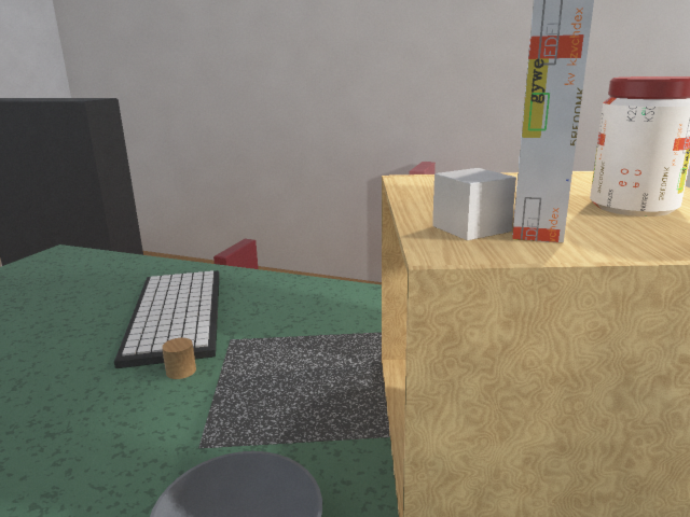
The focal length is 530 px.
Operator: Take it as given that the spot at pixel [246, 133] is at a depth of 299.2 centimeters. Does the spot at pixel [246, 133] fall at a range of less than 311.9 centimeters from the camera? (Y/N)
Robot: Y.
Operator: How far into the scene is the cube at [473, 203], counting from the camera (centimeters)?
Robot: 34.7
